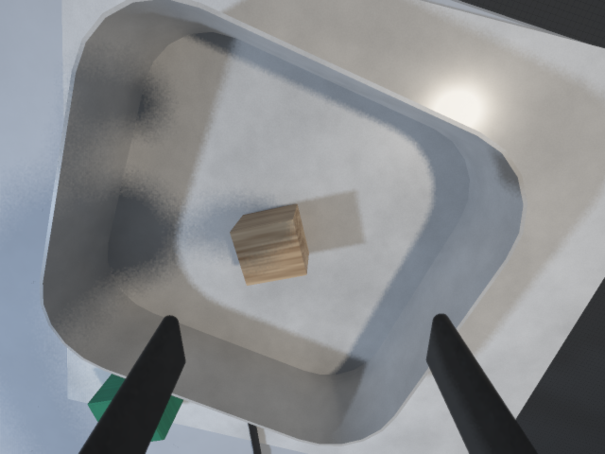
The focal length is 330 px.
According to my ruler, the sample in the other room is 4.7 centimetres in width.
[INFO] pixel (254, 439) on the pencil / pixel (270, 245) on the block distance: 23.1 centimetres.
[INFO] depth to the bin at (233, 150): 24.1 centimetres.
